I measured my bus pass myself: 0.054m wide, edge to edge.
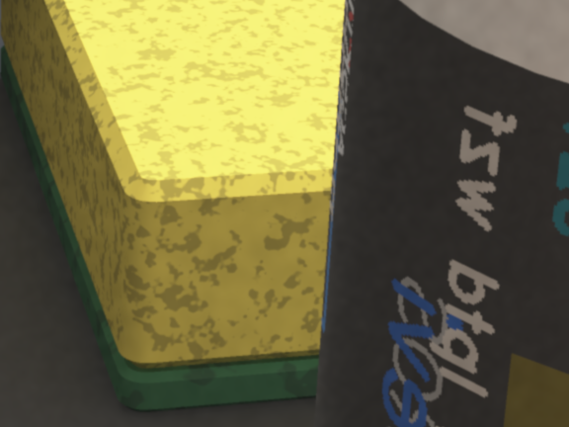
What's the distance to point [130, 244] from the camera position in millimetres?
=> 337 millimetres
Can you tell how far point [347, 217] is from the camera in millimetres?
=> 194 millimetres
